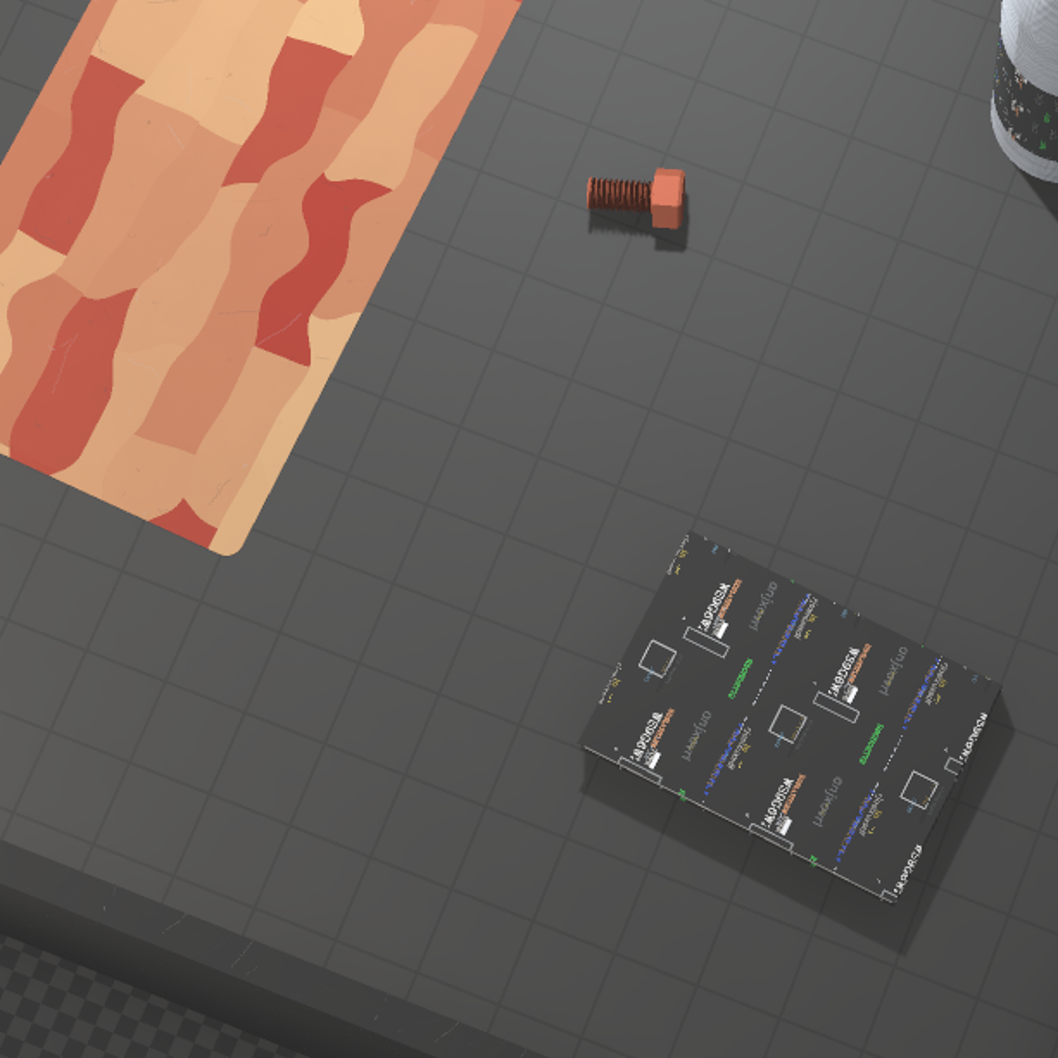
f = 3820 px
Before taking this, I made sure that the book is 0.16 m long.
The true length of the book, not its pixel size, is 0.16 m.
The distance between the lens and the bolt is 1.8 m.
